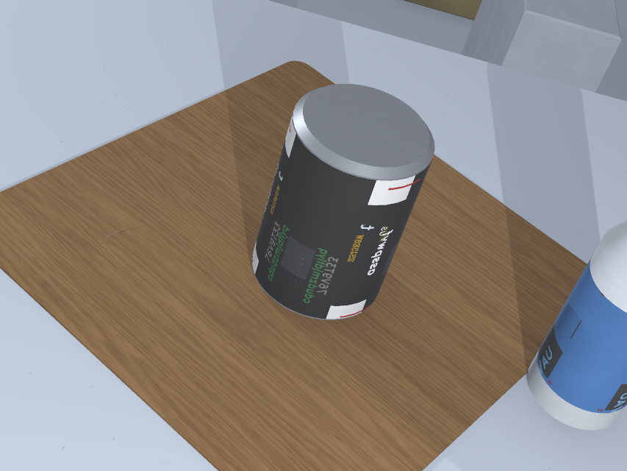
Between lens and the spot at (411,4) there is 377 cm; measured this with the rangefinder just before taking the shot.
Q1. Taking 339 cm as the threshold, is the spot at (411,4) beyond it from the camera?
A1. Yep.

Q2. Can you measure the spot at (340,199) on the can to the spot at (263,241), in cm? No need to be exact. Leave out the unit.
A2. 9

